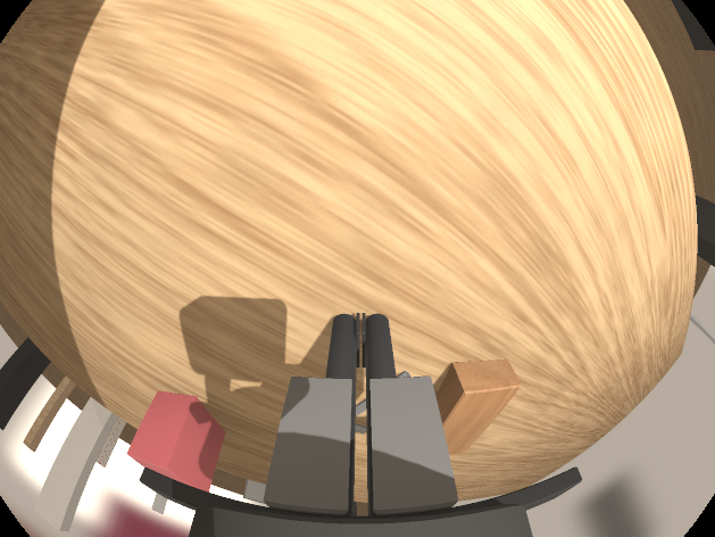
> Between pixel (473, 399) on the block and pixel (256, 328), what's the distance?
12.6 cm
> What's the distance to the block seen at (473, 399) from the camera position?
12.6 cm
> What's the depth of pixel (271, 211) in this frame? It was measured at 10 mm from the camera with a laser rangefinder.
About 10 cm, going by the photo. Is 10 mm a typo?
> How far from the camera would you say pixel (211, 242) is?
10.5 cm
